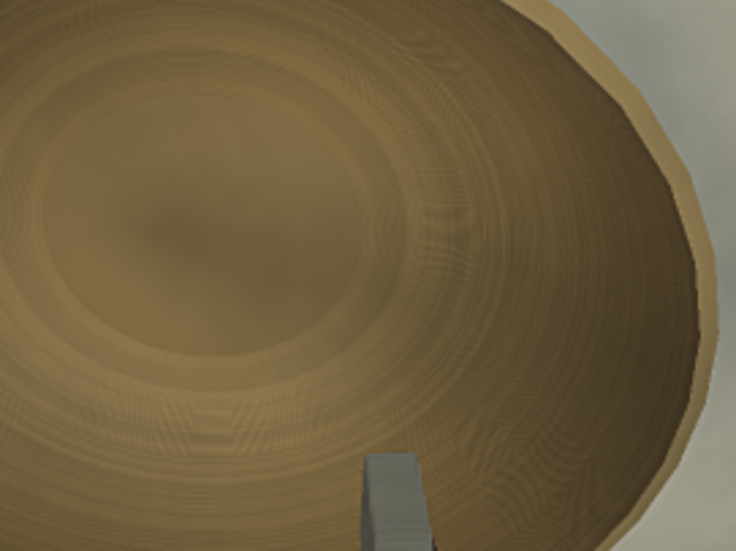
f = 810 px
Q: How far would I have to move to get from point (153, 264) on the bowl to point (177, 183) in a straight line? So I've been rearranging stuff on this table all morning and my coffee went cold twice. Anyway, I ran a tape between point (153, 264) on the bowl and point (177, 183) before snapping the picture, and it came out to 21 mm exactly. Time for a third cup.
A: 21 mm, going by the figure you gave.
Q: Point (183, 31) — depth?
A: It's 136 mm away.
